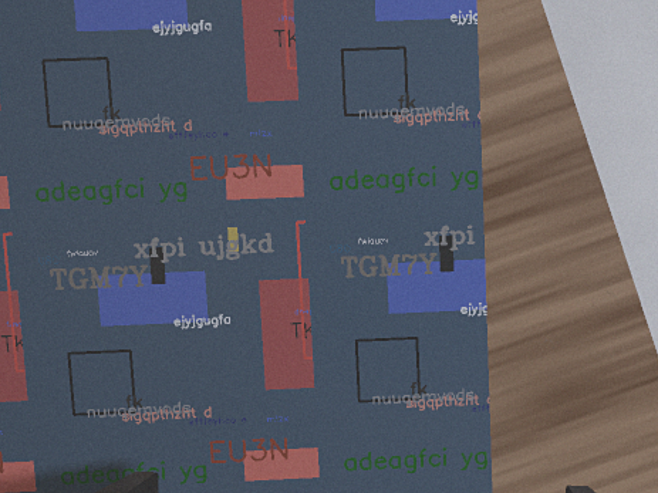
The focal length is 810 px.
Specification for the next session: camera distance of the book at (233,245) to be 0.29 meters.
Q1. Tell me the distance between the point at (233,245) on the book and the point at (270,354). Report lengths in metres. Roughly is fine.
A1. 0.04

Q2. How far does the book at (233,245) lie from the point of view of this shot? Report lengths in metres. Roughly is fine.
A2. 0.28

